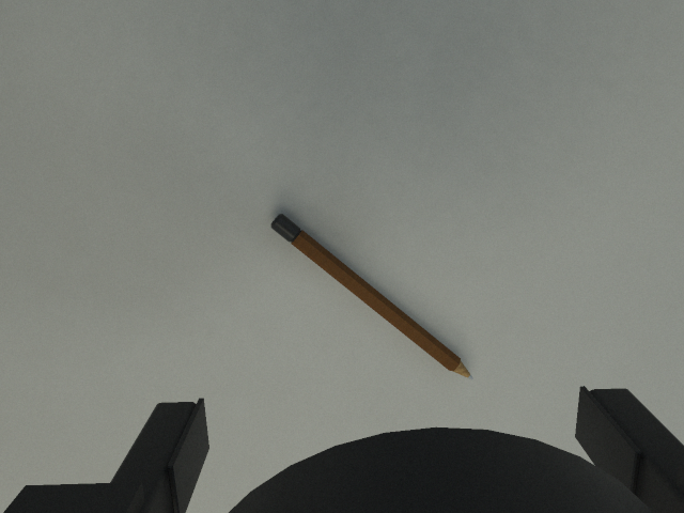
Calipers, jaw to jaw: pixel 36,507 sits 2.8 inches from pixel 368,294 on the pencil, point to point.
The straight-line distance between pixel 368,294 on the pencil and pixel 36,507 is 2.8 inches.
